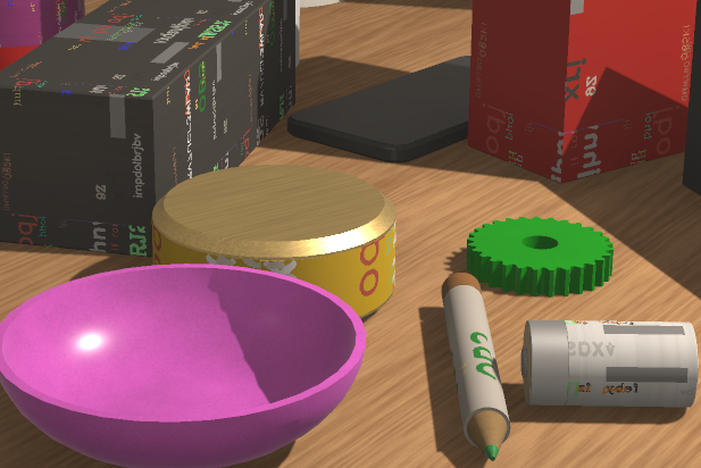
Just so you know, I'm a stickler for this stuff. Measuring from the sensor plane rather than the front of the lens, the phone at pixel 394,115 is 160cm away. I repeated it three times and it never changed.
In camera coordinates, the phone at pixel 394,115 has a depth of 160cm.
